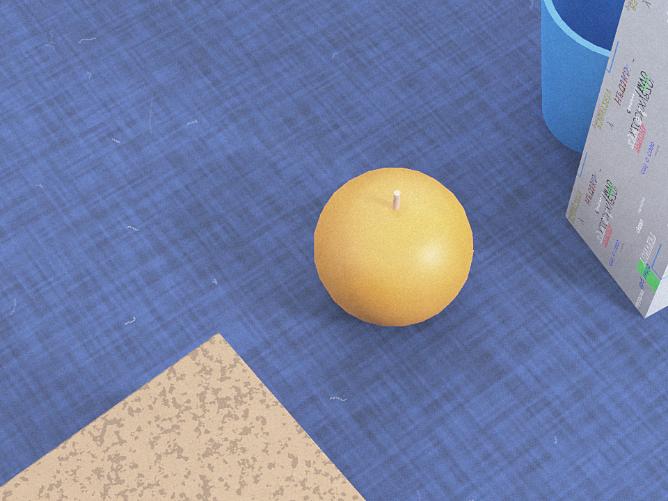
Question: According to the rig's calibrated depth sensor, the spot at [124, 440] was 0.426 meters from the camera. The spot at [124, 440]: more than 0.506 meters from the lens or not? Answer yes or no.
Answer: no

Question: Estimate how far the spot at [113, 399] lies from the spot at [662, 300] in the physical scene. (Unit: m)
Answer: roughly 0.223 meters

